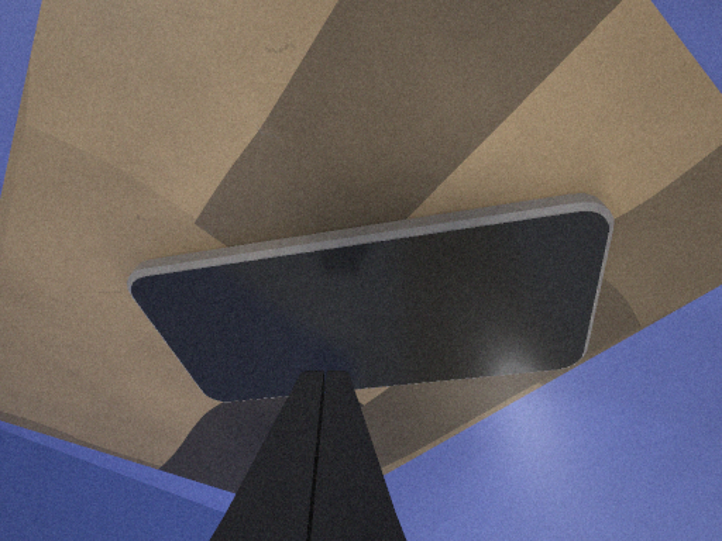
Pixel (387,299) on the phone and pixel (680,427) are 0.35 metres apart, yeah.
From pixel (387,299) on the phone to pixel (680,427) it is 0.35 metres.
